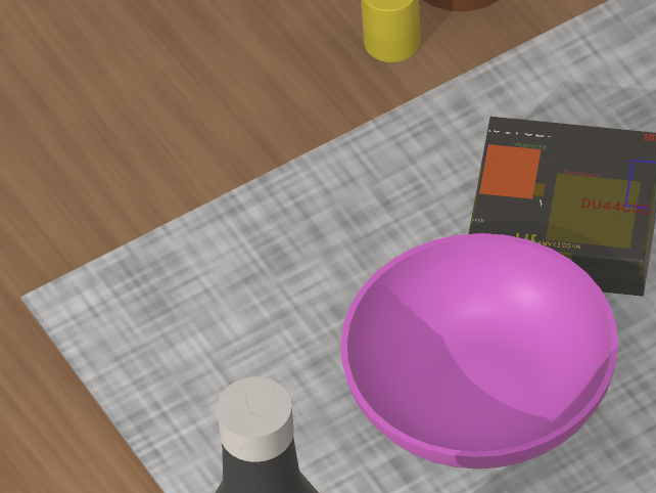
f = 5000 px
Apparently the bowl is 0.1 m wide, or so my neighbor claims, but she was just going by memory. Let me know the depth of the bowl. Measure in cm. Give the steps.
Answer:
True size: about 12.6 cm
Opposite edges: (341, 360), (617, 341)
Apparent size = sqrt((617 - 341)^2 + (360 - 341)^2) = 277 px
Depth = focal length * true size / apparent size = 5000 * 12.6 / 277 = 227.4 cm
